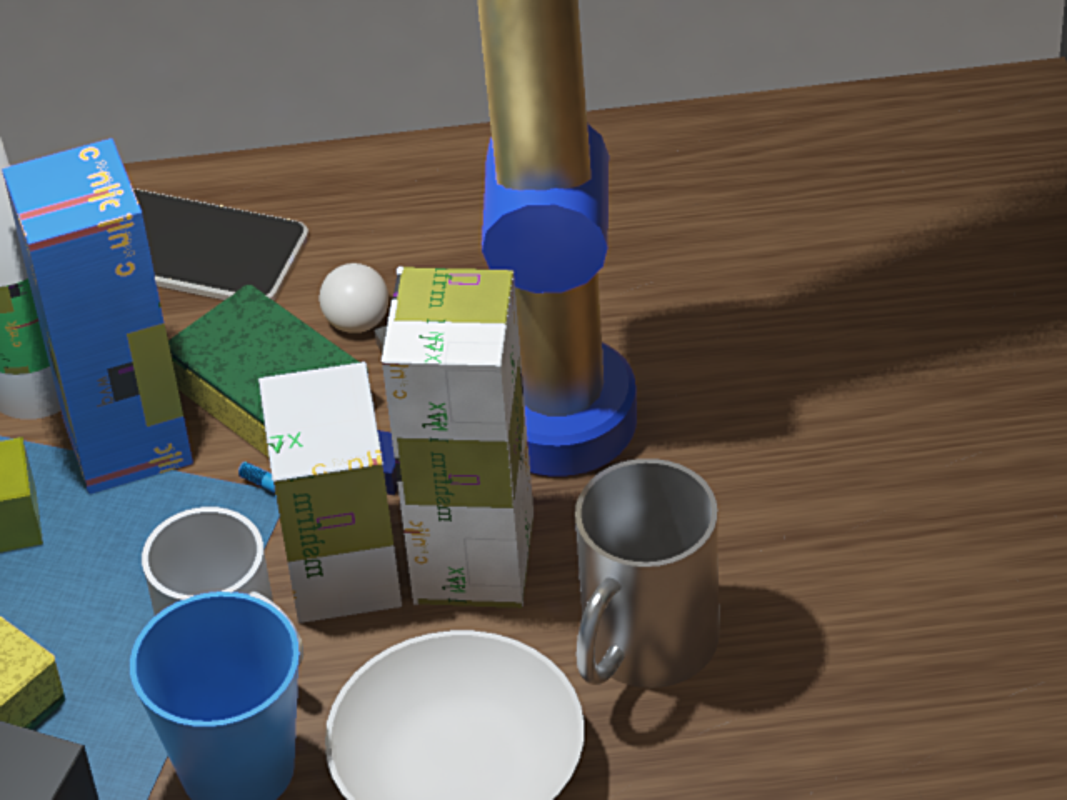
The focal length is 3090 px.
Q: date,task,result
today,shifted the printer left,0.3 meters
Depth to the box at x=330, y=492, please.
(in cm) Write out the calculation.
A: Actual size ~ 14.5 cm
Edge pixels: (312, 370), (349, 614)
Size in the image = sqrt((349 - 312)**2 + (614 - 370)**2) = 247 px
Depth = focal length * actual size / size in the image = 3090 * 14.5 / 247 = 181.4 cm
